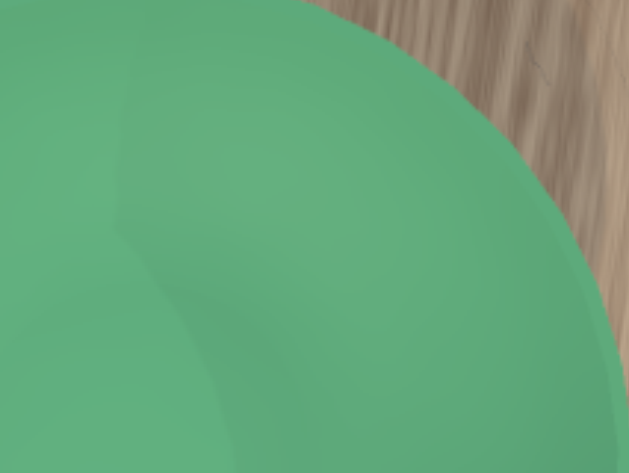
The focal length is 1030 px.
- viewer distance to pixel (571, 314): 19 centimeters
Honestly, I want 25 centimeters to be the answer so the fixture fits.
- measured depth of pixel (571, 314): 19 centimeters
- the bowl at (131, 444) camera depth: 20 centimeters
